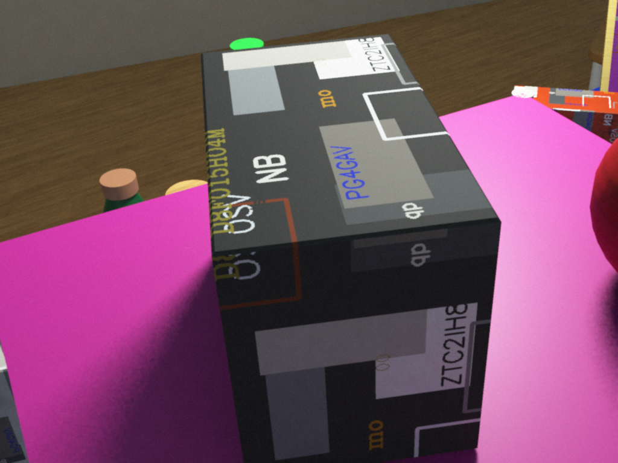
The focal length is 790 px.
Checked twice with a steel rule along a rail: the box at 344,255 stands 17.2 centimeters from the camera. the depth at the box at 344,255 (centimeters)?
17.2 centimeters
